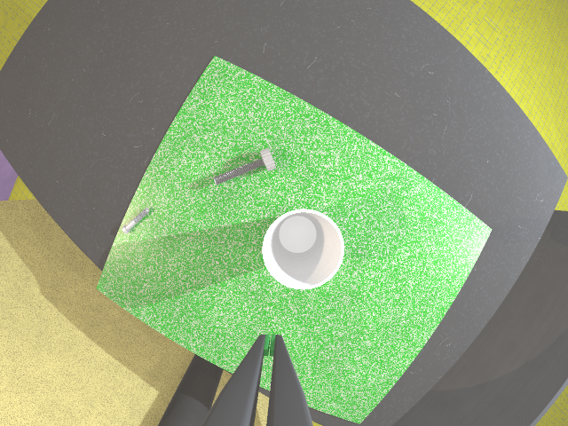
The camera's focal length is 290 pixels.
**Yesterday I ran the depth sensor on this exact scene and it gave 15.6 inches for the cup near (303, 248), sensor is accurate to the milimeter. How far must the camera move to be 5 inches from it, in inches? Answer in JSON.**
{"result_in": 10.6}

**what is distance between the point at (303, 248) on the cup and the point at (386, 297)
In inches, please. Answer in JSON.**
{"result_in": 5.8}

